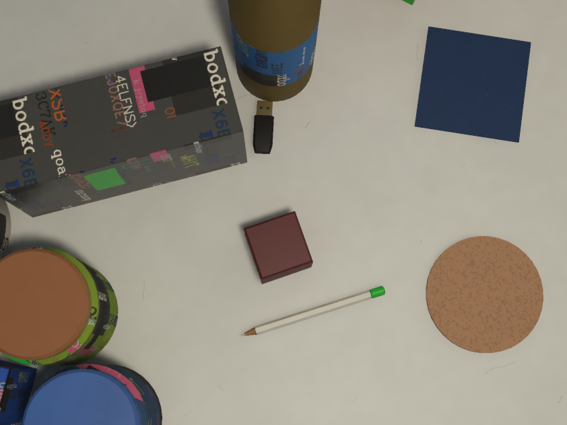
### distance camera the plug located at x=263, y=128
72.5 cm.

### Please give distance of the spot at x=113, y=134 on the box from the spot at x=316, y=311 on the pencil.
20.1 cm.

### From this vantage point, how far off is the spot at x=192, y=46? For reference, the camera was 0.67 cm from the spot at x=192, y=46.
About 74.5 cm, going by the photo. Is 0.67 cm a typo?

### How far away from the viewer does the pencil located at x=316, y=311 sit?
70.6 cm.

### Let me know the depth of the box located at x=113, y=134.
63.2 cm.

